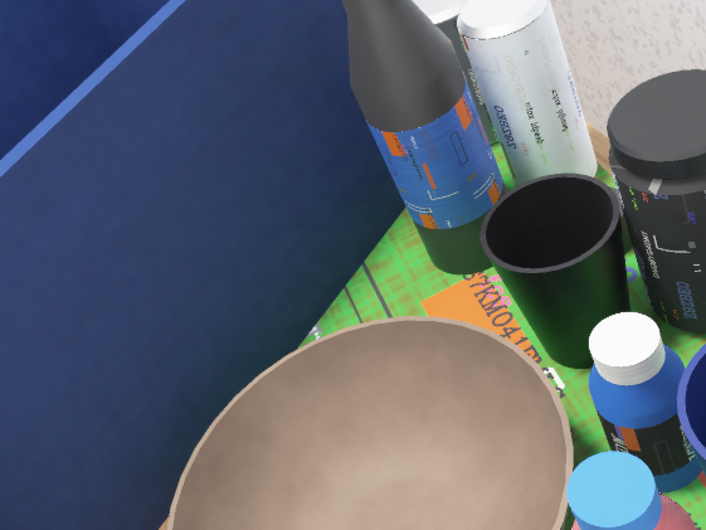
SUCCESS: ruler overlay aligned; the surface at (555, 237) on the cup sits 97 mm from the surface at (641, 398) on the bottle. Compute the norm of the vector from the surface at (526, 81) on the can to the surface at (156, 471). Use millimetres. 216 mm
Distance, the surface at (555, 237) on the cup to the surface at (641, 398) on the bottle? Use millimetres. 97 mm
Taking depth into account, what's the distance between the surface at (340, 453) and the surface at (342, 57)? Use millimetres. 171 mm
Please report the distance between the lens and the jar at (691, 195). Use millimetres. 338 mm
